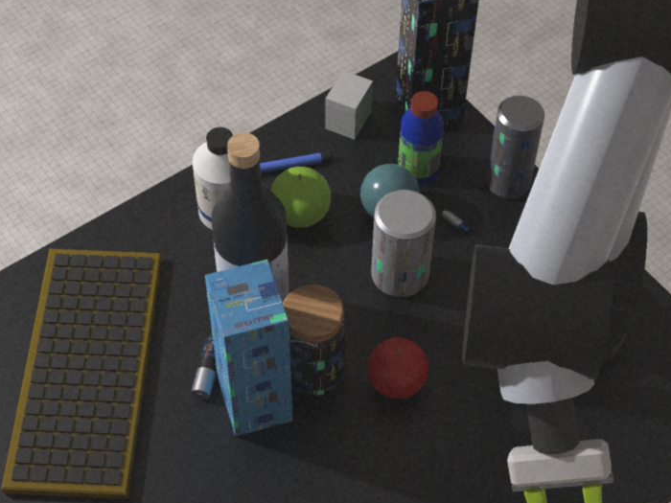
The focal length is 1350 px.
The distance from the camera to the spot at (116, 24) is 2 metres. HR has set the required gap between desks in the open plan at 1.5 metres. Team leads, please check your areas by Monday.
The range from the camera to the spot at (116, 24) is 2 metres.
